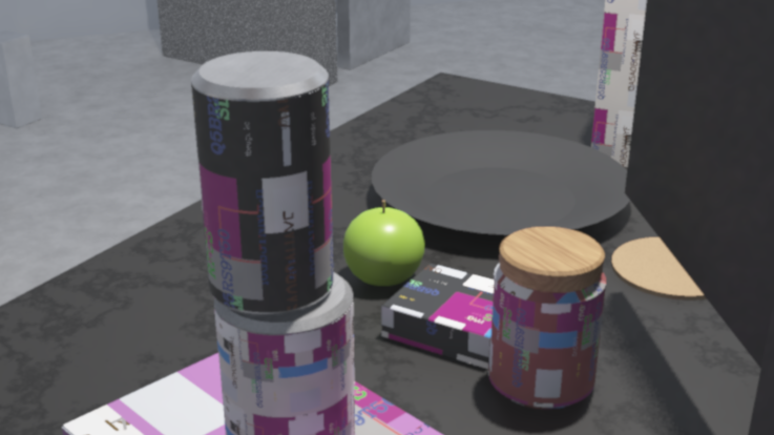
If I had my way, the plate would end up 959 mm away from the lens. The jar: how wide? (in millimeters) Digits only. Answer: 67
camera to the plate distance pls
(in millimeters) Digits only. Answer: 981
